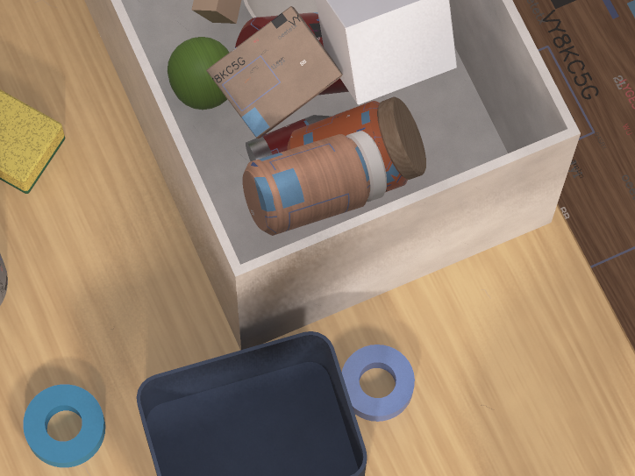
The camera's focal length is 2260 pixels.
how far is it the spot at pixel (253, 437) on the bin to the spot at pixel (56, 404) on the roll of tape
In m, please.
~0.17 meters
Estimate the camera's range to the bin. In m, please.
~1.95 meters
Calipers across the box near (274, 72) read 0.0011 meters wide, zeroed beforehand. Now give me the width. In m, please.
That 0.0011 meters doesn't fit this picture. I'd estimate 0.09 meters.
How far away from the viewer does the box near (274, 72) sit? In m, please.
~1.87 meters
